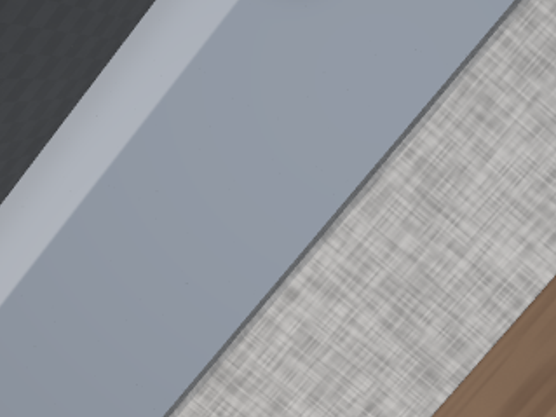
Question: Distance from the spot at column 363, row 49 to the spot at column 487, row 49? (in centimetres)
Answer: ~75.3 cm

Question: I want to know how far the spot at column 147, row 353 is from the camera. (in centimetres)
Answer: Roughly 107.4 cm from the viewpoint.

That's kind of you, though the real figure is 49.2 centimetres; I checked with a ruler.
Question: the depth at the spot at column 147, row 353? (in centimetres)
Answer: 49.2 cm, as you mentioned.

